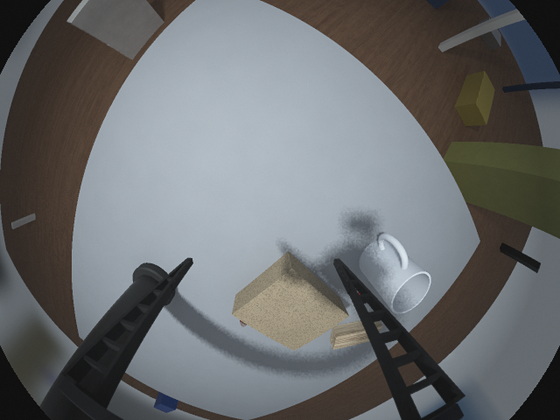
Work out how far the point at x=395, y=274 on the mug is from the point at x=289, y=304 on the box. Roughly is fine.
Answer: 0.15 metres
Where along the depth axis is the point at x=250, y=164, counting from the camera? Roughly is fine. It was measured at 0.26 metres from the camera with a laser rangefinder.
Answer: 0.26 metres
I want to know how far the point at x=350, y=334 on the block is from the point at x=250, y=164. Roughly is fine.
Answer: 0.37 metres
